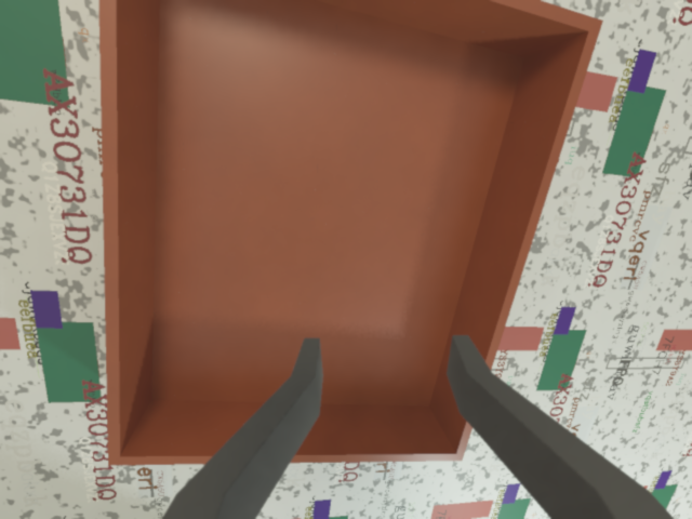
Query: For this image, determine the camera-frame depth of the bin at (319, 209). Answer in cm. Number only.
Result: 24.6
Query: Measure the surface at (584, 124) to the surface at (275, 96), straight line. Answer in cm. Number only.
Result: 23.9
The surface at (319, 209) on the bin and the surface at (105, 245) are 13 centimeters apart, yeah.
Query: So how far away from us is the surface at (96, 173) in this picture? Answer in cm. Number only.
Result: 21.6
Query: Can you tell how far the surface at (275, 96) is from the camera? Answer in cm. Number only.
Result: 21.8
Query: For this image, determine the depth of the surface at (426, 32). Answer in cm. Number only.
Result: 22.3
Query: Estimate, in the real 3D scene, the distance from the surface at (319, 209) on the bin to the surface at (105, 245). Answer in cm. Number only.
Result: 13
